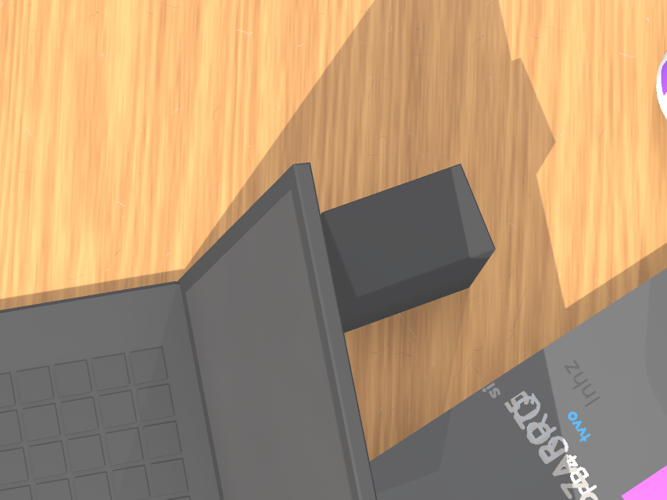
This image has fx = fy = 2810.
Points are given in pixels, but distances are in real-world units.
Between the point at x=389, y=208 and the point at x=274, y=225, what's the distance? 0.11 m
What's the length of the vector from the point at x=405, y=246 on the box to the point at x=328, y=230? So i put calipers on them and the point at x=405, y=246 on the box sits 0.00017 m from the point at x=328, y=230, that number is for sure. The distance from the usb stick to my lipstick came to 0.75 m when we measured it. It looks closer to 0.04 m, so I'd double-check that 0.00017 m.
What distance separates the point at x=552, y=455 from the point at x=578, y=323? 0.08 m
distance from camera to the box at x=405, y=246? 1.35 m
